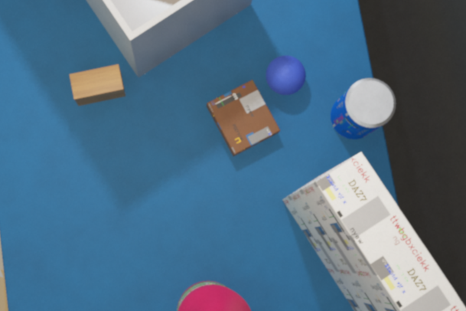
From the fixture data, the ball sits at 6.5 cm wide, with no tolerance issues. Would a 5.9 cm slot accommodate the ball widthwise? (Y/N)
N
